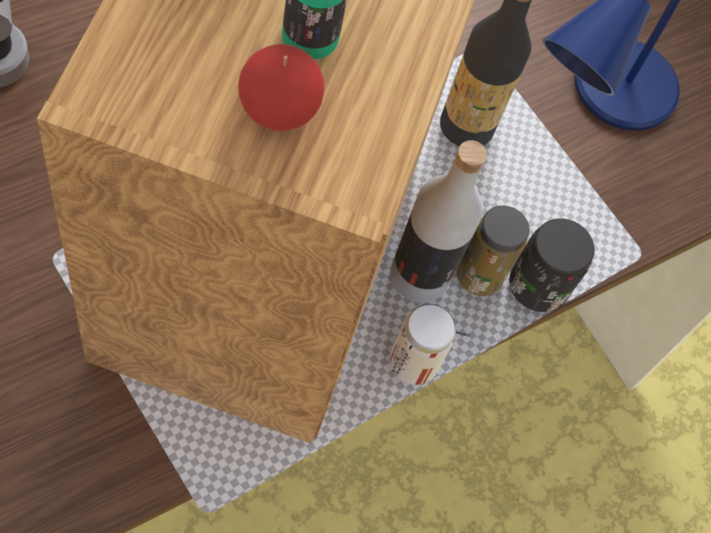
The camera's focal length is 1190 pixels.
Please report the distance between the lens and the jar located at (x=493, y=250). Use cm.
Roughly 138.6cm.
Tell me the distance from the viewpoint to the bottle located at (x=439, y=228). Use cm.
Roughly 130.9cm.
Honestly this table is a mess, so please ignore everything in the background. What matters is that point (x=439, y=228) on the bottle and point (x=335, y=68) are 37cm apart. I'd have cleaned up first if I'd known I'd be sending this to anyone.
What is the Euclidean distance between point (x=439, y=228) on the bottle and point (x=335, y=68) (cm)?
37cm.
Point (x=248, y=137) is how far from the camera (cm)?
Roughly 92.3cm.
